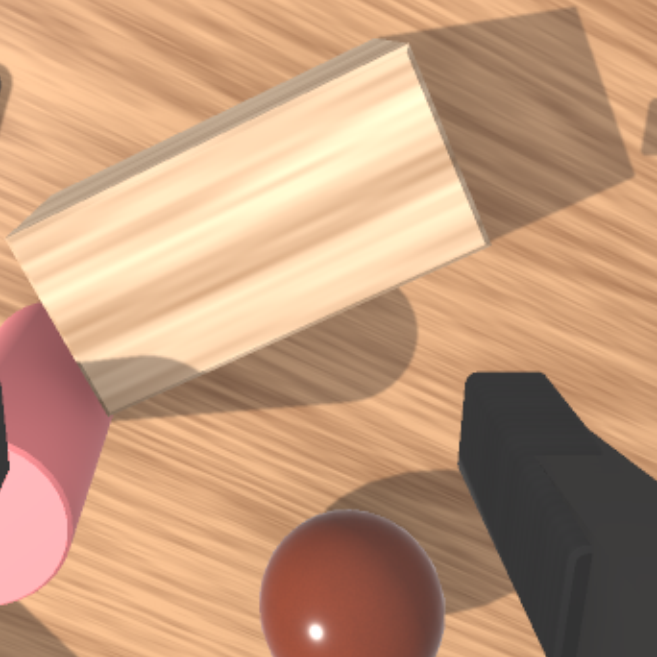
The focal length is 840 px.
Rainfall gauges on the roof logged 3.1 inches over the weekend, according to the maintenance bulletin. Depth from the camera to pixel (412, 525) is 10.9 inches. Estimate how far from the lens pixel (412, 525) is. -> 10.9 inches
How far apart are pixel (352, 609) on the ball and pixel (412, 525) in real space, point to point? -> 2.2 inches
